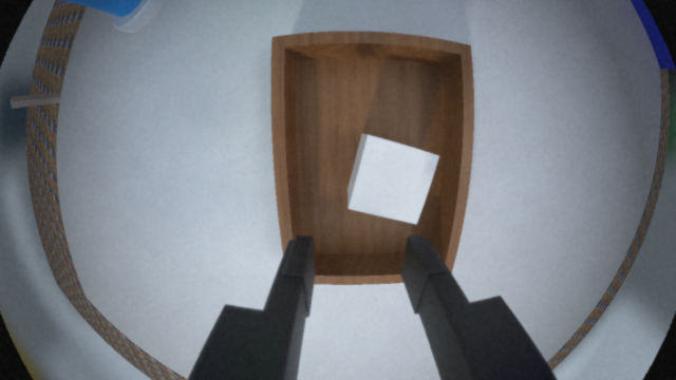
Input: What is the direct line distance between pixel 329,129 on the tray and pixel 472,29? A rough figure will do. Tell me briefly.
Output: A string stretched from pixel 329,129 on the tray to pixel 472,29 would measure 6 inches.
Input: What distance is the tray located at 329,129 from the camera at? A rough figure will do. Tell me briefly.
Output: The tray located at 329,129 sits 6 inches from the camera.
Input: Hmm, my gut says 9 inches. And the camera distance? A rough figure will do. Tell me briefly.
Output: Seen from the camera, the tray located at 329,129 lies at a depth of 6 inches.
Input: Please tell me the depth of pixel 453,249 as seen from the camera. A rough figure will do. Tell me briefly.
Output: The camera sees pixel 453,249 at a depth of 5 inches.
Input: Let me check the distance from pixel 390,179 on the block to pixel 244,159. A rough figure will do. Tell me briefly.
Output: The distance from pixel 390,179 on the block to pixel 244,159 is 4 inches.
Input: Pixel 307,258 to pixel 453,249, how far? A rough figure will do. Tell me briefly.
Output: The distance from pixel 307,258 to pixel 453,249 is 4 inches.
